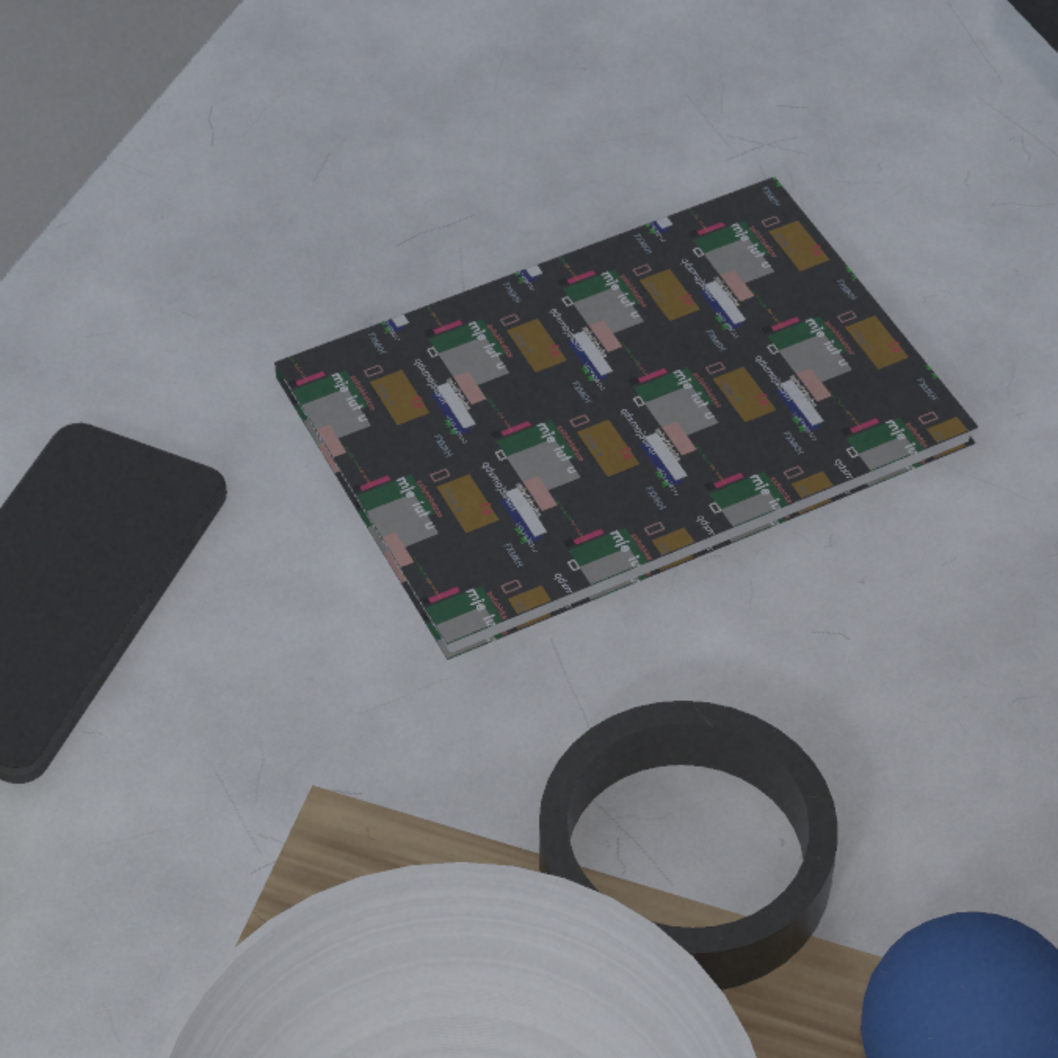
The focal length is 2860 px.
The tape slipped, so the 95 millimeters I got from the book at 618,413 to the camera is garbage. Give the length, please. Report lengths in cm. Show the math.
Depth ≈ 103.6 cm
Edge pixels: (358, 512), (874, 300)
Size in pixels = √((874 - 358)² + (512 - 300)²) = 558 px
Physical size = depth × size in pixels / focal length = 103.6 × 558 / 2860 = 20.2 cm
